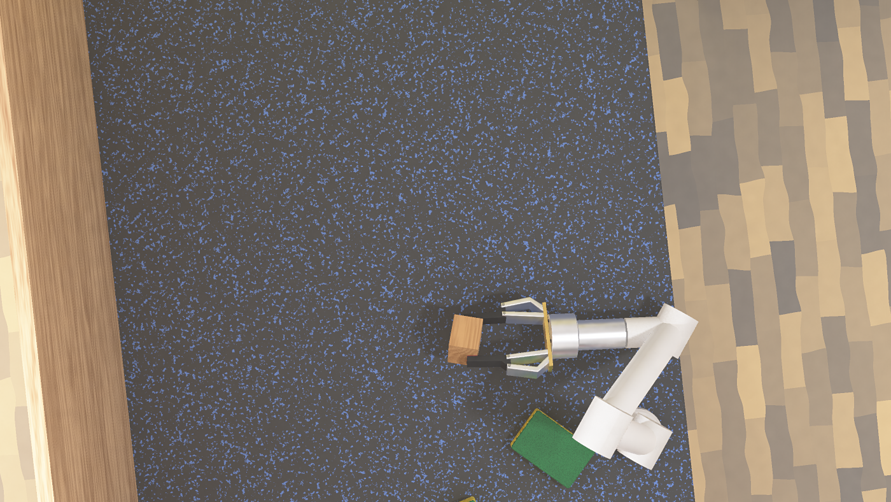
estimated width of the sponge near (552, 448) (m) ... 0.07
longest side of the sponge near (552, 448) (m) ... 0.11
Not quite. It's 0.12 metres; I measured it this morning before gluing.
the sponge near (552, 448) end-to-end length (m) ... 0.12
